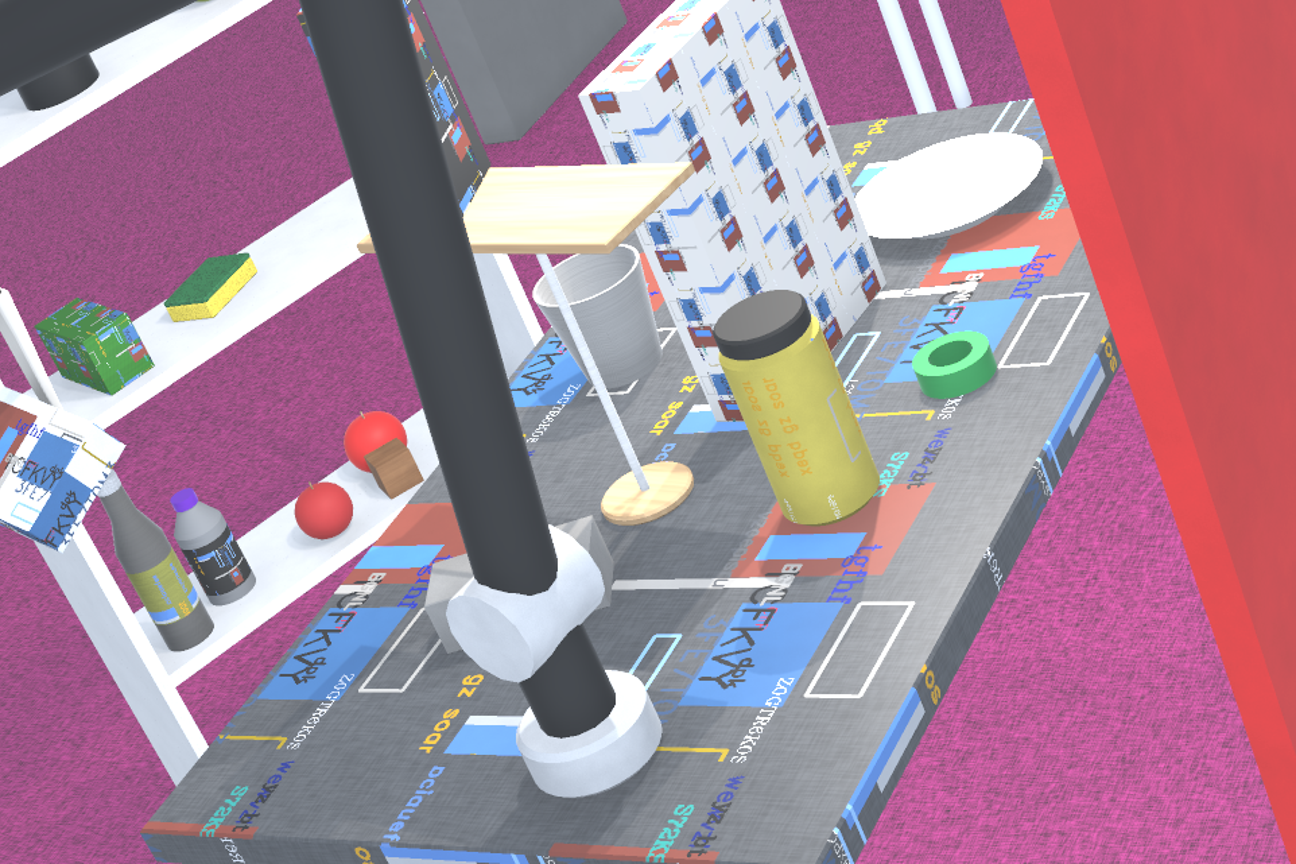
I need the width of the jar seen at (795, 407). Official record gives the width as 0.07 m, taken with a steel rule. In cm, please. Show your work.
Real size ≈ 7.0 cm (from the question)
No estimate is needed, so the answer is 7.0 cm.
